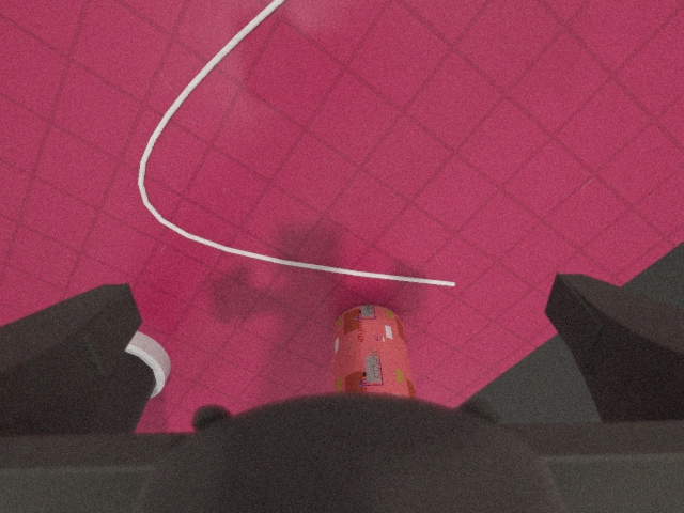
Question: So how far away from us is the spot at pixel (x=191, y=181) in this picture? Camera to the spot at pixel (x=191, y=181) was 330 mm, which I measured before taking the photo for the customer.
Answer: 330 mm

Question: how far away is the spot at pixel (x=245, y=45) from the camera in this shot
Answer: 276 mm

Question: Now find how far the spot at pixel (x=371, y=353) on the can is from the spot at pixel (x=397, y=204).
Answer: 129 mm

